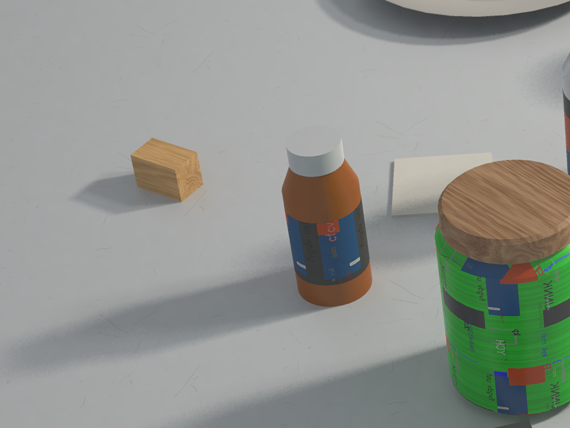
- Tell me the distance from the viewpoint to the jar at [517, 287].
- 89.4cm
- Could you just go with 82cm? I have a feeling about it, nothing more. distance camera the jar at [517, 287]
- 89.4cm
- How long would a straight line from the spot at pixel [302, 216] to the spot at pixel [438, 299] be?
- 9.1cm
